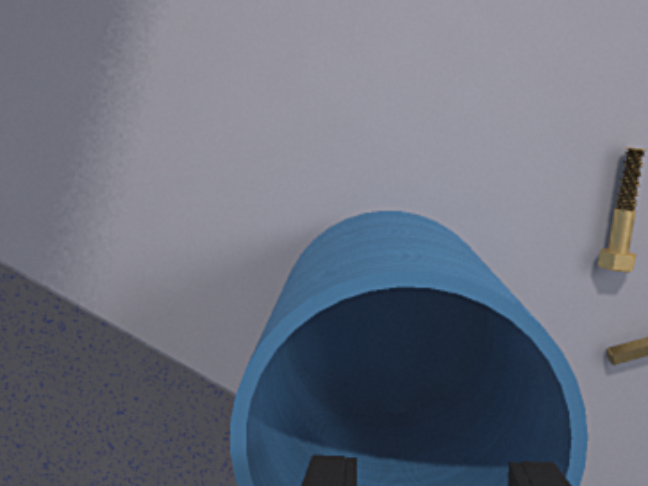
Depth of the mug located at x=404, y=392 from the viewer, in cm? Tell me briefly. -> I'd estimate 20 cm.
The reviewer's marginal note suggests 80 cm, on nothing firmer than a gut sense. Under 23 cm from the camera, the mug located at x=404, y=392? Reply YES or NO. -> YES
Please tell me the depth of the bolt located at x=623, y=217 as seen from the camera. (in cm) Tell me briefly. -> 18 cm, roughly.
